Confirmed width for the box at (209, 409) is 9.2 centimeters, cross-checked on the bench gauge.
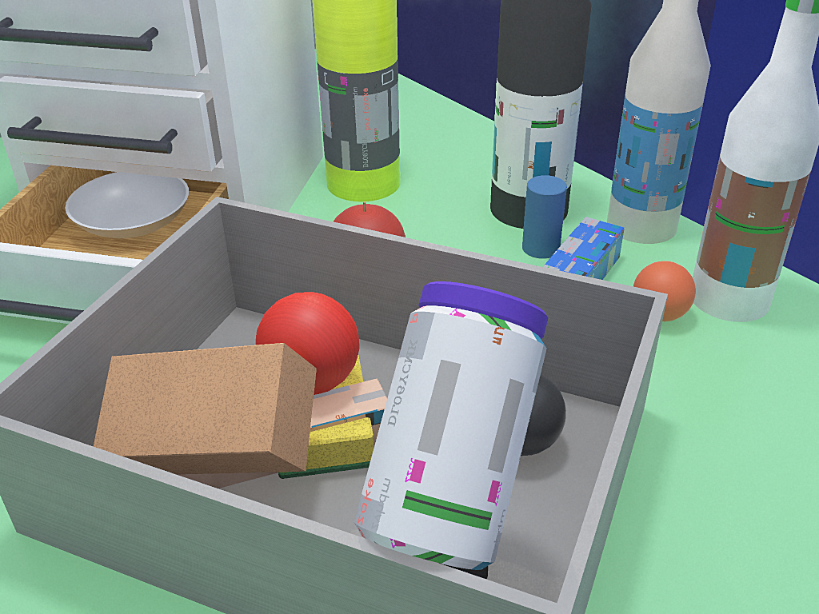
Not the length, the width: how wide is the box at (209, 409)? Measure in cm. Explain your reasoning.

True span = 9.2 cm (given)
So the width is 9.2 cm.
